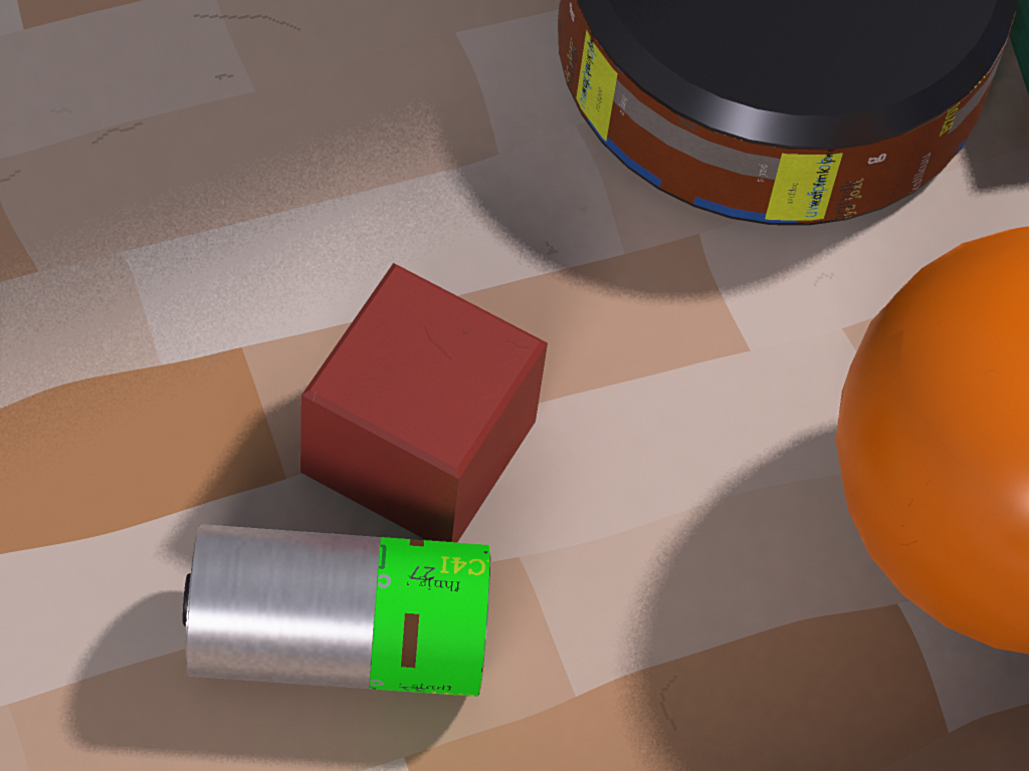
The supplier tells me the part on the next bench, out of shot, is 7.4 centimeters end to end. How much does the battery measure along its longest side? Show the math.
Depth: about 50.4 cm
Edges: (183, 599), (487, 621)
Span in pixels = sqrt((487 - 183)^2 + (621 - 599)^2) = 305 px
Focal length: about 3030 px
Actual span = depth * span in pixels / focal length = 50.4 * 305 / 3030 = 5.1 cm
